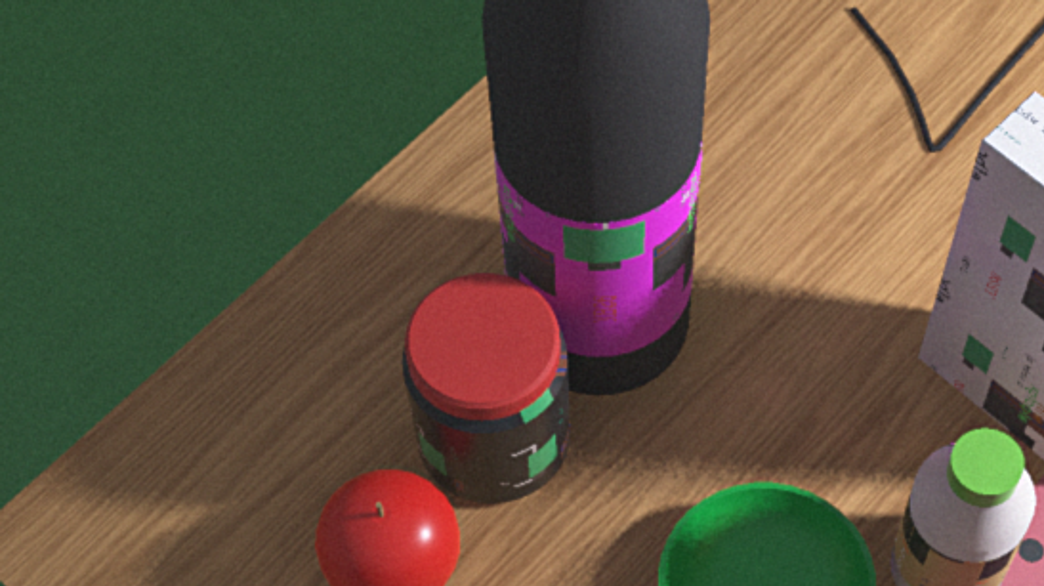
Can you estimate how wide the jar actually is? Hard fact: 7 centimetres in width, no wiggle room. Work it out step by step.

Actual size ≈ 7.0 cm (from the question)
There's nothing to calculate: the width is 7.0 cm.
